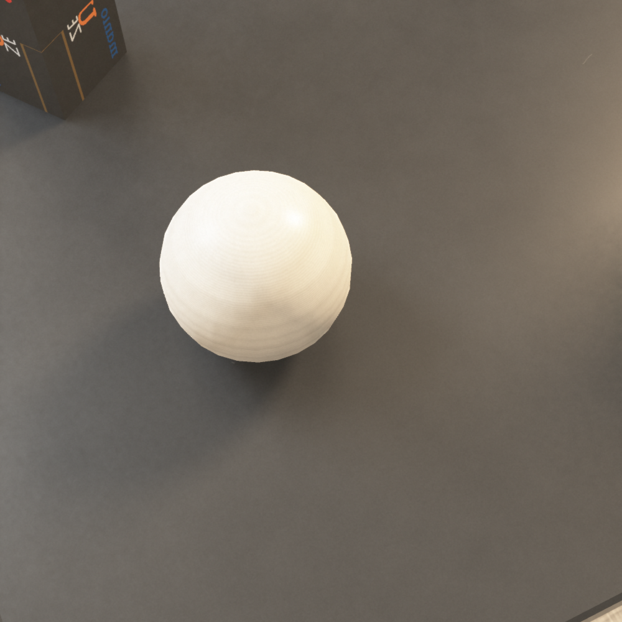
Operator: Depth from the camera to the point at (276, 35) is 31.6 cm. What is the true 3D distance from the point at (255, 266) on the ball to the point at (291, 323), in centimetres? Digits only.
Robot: 1.7
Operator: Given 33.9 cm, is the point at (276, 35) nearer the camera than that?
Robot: yes
